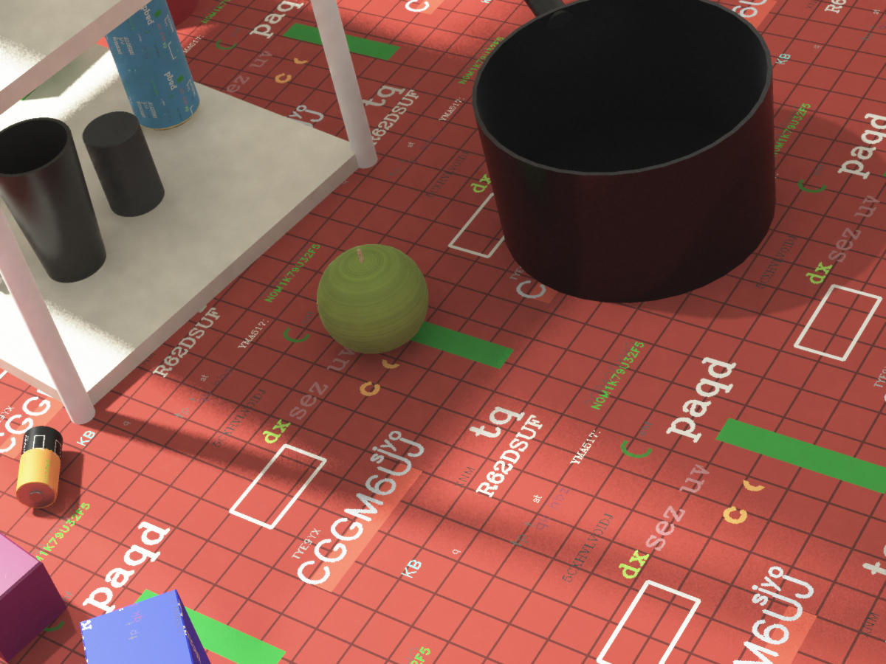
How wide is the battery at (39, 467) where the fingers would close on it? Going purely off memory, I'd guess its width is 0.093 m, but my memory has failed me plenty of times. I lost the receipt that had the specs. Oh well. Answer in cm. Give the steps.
Depth ≈ 114.1 cm
Edge pixels: (20, 464), (59, 469)
Size in the image = √((59 − 20)² + (469 − 464)²) = 39 px
Focal length ≈ 1760 px
Real size = depth × size in the image ÷ focal length = 114.1 × 39 ÷ 1760 = 2.5 cm
